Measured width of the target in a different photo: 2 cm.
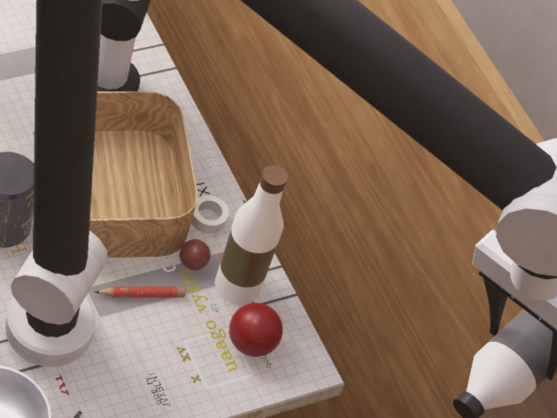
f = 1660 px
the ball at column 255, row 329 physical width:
6 cm
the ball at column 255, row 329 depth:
201 cm
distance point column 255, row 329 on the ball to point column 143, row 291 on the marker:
16 cm
